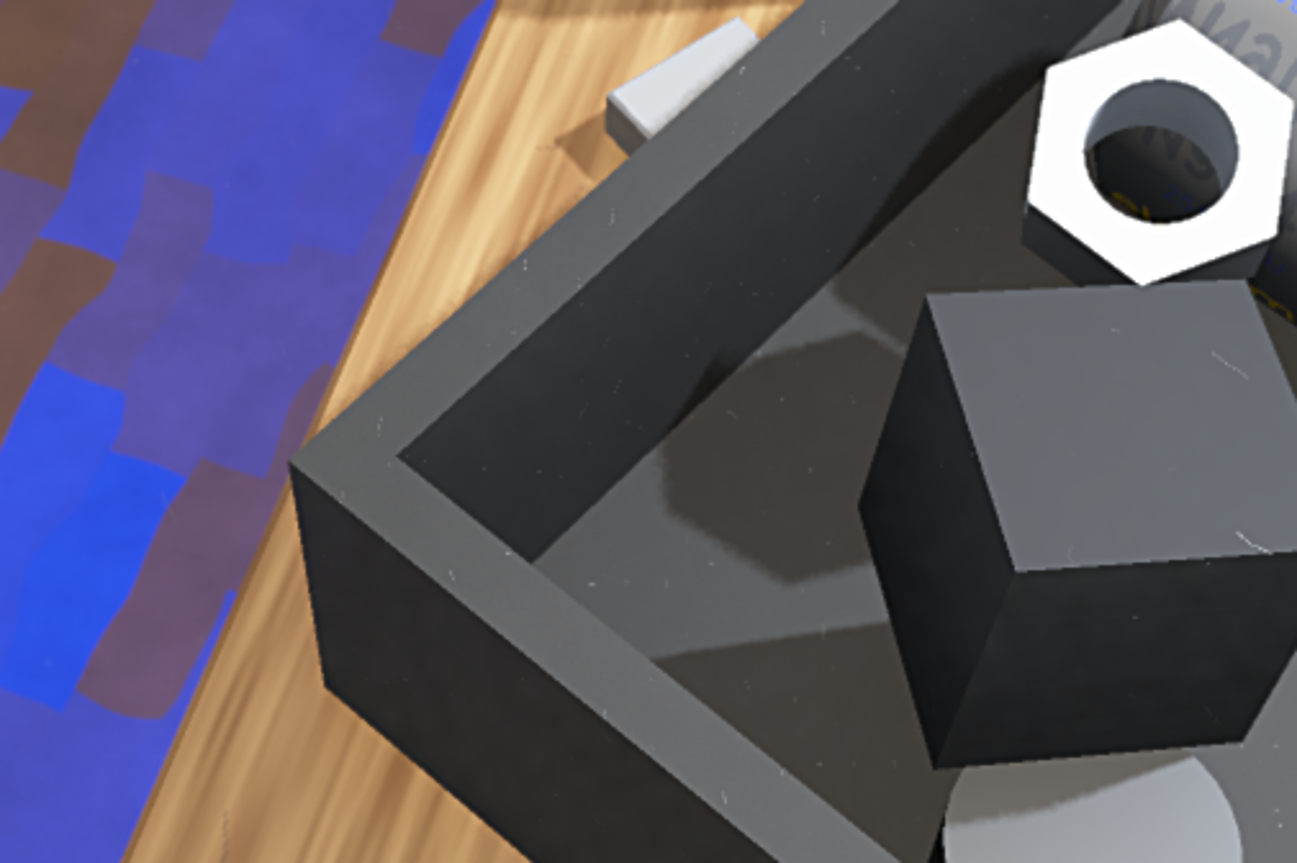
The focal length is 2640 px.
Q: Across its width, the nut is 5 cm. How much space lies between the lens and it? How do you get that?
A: Actual size = 5.0 cm (given)
Edge pixels: (1035, 140), (1279, 175)
Size in the image = √((1279 − 1035)² + (175 − 140)²) = 246 px
Distance = focal length × actual size / size in the image = 2640 × 5.0 / 246 = 53.7 cm
